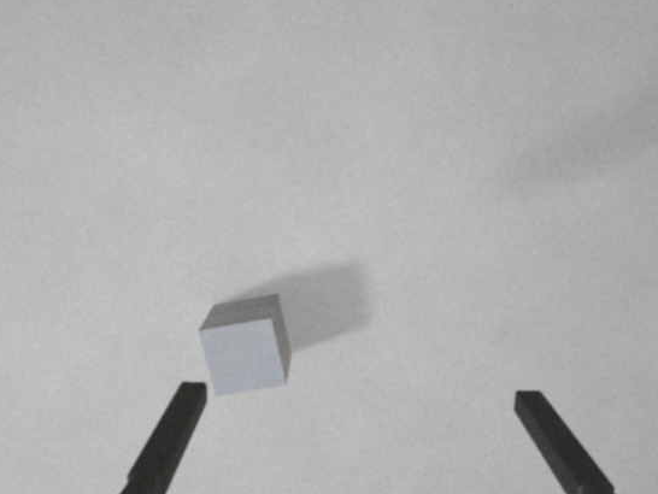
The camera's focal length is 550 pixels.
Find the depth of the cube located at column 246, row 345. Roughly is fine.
about 22 cm
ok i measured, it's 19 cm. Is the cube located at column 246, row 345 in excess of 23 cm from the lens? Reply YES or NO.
NO
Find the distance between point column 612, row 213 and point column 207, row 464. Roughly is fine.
about 19 cm
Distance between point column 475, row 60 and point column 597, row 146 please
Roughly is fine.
about 5 cm
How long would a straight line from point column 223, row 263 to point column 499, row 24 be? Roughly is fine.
about 13 cm
